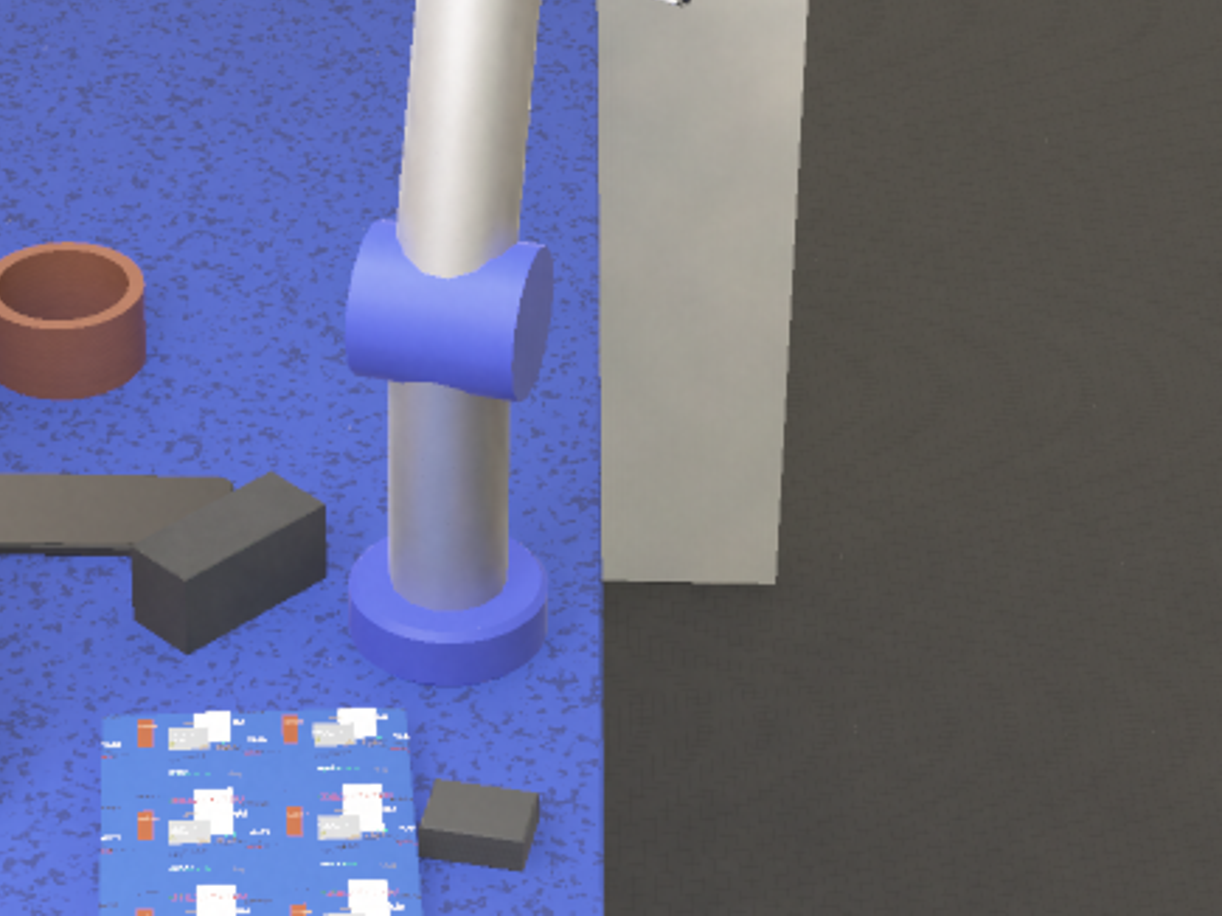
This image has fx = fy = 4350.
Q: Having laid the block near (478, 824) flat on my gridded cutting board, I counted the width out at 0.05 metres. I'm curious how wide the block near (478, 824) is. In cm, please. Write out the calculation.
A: True size = 5.0 cm (from the question)
So the width is 5.0 cm.
